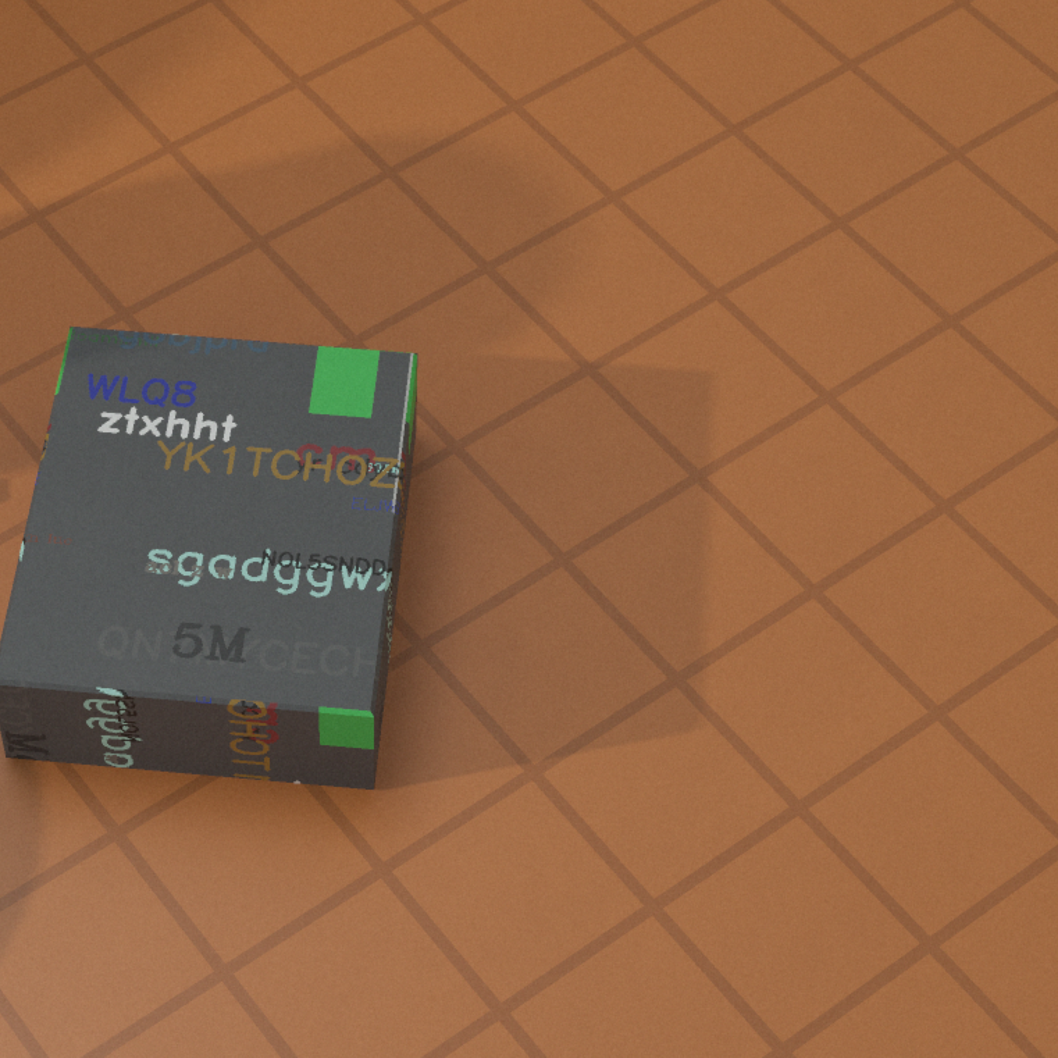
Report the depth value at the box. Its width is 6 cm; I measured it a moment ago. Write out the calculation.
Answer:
Real size = 6.0 cm (as stated)
Edge pixels: (23, 538), (399, 572)
Size in pixels = sqrt((399 - 23)**2 + (572 - 538)**2) = 378 px
Focal length ~ 2690 px
Distance = focal length * real size / size in pixels = 2690 * 6.0 / 378 = 42.7 cm
